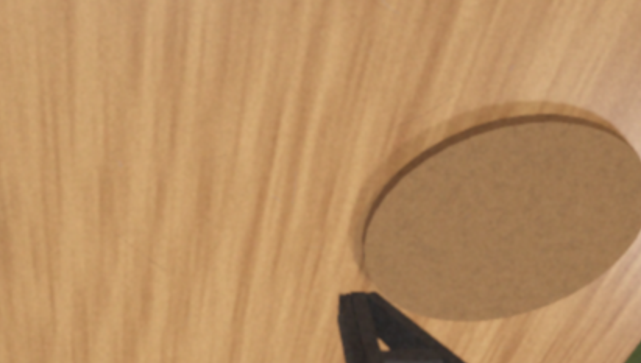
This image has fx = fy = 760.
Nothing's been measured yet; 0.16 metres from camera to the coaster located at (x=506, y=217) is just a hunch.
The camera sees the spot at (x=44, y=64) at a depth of 0.189 metres.
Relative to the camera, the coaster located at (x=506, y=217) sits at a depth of 0.246 metres.
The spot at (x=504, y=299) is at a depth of 0.275 metres.
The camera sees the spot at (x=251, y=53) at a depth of 0.197 metres.
